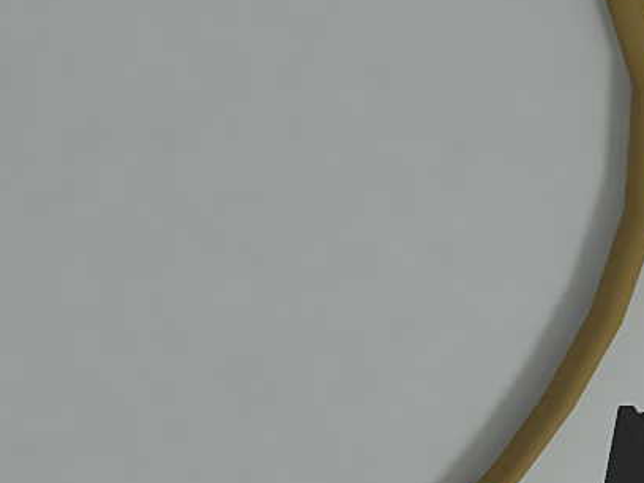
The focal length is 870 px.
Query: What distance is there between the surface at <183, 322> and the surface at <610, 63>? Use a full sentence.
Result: As the crow flies, the surface at <183, 322> to the surface at <610, 63> is 9.6cm.
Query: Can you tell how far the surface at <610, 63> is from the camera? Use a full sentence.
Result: In camera coordinates, the surface at <610, 63> has a depth of 16.1cm.
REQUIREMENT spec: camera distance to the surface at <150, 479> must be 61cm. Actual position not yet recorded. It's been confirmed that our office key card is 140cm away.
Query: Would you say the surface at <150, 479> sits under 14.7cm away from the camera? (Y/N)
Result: N.
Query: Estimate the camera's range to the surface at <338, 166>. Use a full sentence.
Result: Measured from the camera, the surface at <338, 166> is 16.6cm away.
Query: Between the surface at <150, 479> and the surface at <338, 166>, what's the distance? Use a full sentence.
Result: The distance from the surface at <150, 479> to the surface at <338, 166> is 8.4cm.
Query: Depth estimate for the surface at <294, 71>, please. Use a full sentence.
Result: In camera coordinates, the surface at <294, 71> has a depth of 15.8cm.
